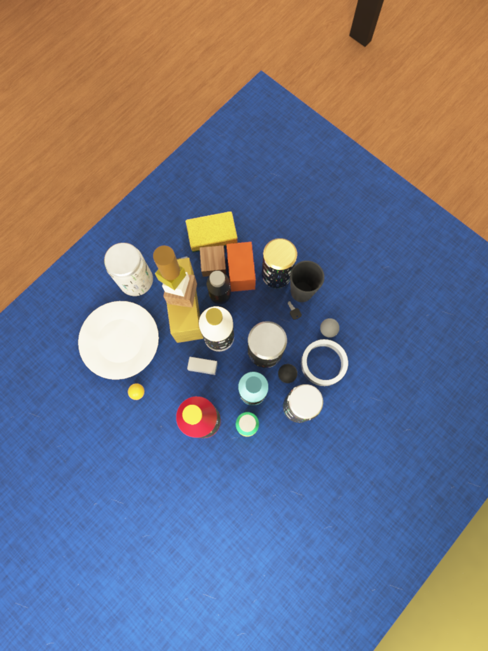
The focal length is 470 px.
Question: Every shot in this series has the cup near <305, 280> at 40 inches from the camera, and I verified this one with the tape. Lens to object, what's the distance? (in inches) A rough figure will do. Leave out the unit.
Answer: 40

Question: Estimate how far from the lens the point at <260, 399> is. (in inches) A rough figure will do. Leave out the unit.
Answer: 35

